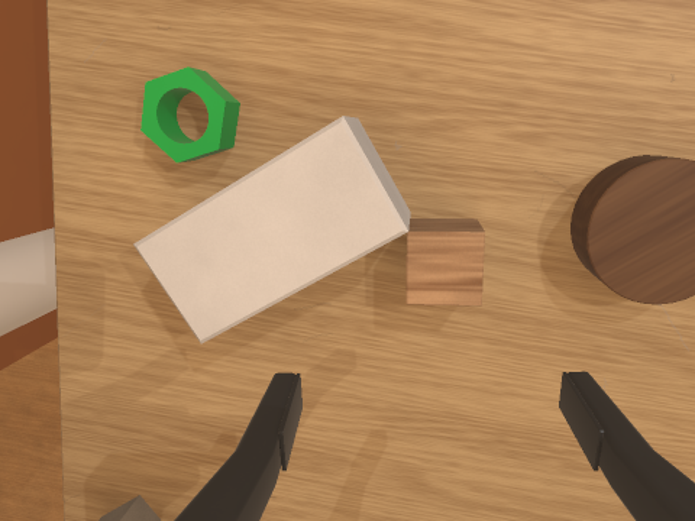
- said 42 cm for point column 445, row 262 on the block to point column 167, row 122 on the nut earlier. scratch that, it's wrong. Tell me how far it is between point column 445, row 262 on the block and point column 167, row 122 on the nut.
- 12.6 cm
